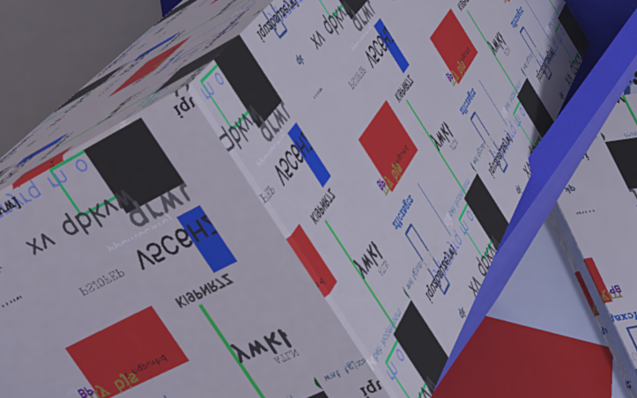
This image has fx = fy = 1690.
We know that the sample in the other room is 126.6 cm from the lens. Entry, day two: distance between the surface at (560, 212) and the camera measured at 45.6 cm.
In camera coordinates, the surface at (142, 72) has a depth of 25.5 cm.
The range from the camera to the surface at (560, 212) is 45.6 cm.
